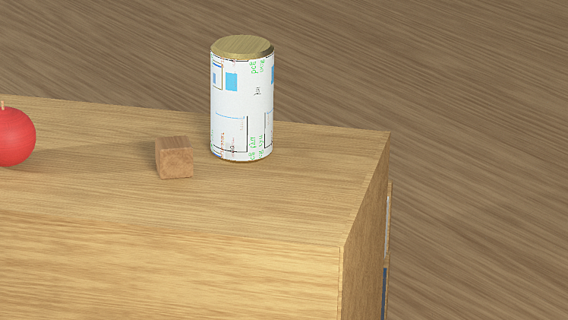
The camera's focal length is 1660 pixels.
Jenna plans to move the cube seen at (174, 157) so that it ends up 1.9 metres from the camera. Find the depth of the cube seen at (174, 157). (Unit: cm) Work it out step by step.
Physical size ≈ 3.8 cm
Endpoints: (155, 158), (192, 156)
Size in the image = √((192 - 155)² + (158 - 156)²) = 37 px
Distance from the camera = focal length × physical size / size in the image = 1660 × 3.8 / 37 = 170.5 cm
